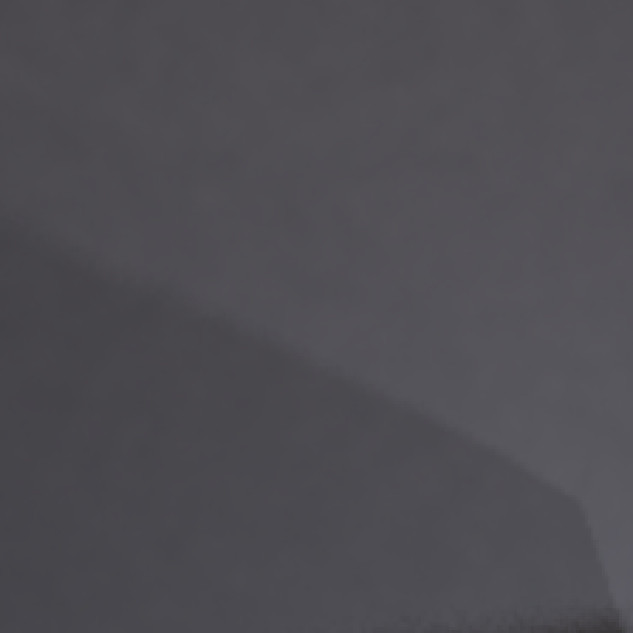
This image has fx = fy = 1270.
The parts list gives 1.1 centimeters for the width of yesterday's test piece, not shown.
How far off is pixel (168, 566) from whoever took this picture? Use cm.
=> 11 centimeters
